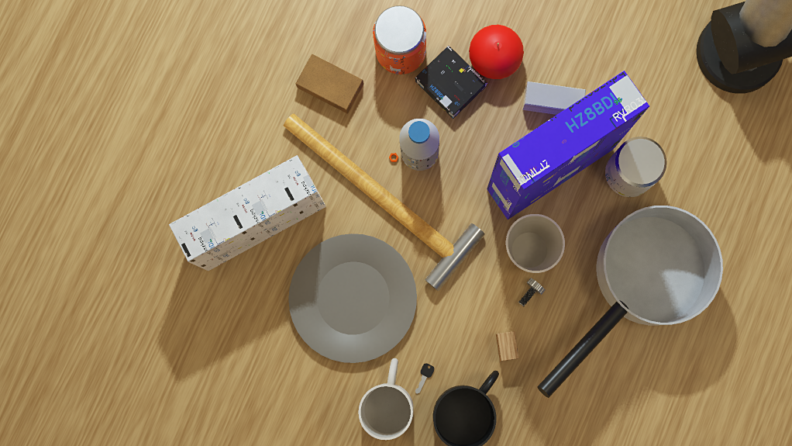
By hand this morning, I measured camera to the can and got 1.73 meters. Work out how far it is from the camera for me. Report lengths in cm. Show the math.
Depth ~ 173.0 cm, as given
No estimate is needed, so the answer is 173.0 cm.
